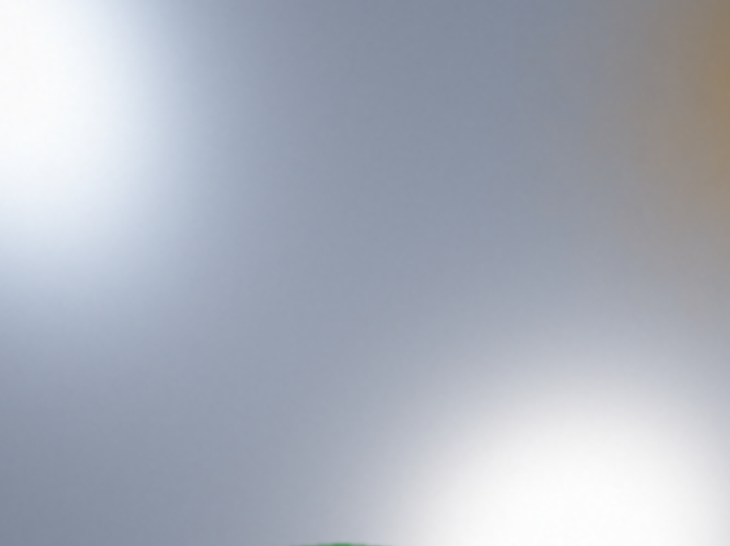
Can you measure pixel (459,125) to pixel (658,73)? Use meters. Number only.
0.154
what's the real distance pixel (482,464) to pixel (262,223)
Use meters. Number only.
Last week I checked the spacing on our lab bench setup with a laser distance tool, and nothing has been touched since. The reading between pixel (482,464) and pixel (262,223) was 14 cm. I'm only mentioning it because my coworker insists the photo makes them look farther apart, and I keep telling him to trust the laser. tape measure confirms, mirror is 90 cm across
0.14
